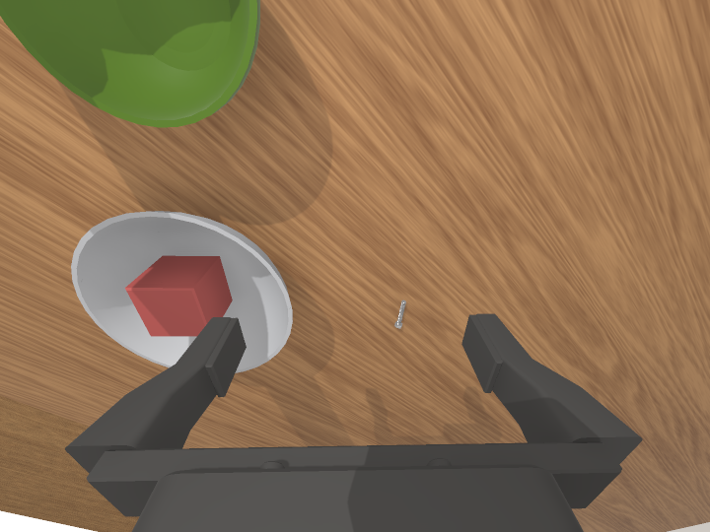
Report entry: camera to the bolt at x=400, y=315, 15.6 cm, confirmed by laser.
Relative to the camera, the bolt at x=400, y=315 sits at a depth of 15.6 cm.
